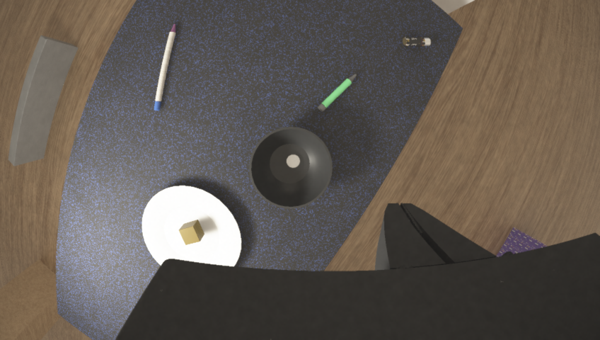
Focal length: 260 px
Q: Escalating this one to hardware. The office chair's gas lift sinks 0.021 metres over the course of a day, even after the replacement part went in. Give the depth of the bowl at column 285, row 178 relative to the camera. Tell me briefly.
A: Roughly 0.4 metres from the viewpoint.
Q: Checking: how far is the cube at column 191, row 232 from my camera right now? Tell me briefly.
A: Roughly 0.375 metres from the viewpoint.
